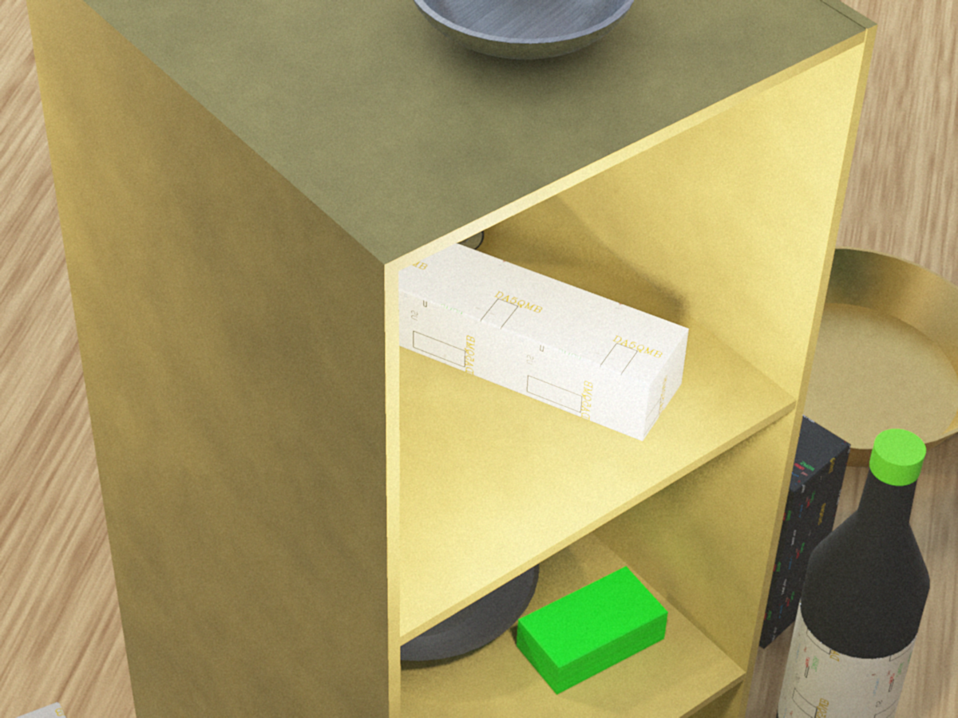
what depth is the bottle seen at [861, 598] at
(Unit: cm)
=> 122 centimetres
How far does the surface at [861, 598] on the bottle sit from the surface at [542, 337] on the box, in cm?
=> 36 centimetres
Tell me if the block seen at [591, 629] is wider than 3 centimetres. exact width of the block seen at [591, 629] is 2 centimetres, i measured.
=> No
